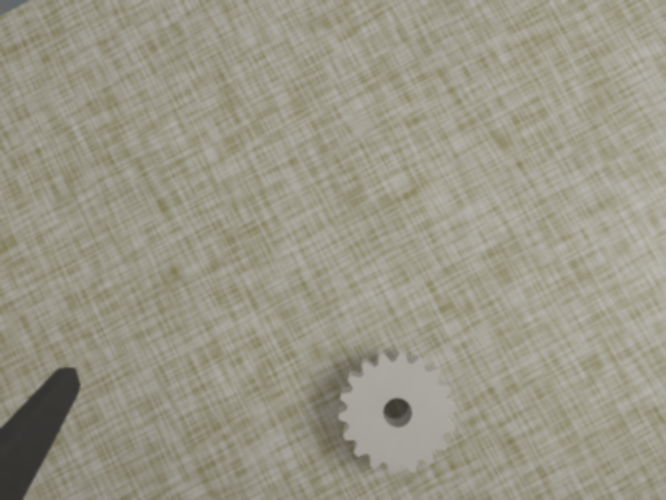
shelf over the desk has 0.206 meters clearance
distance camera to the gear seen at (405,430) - 0.202 meters.
